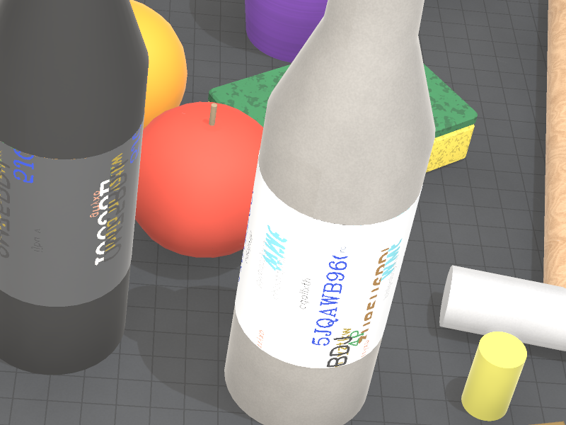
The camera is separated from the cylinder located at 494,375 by 59.1 cm.
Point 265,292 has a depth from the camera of 54.9 cm.
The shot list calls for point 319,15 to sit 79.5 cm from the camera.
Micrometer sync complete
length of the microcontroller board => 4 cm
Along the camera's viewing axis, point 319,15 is 74.5 cm out.
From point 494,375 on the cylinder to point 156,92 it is 20 cm.
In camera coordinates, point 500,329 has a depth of 63 cm.
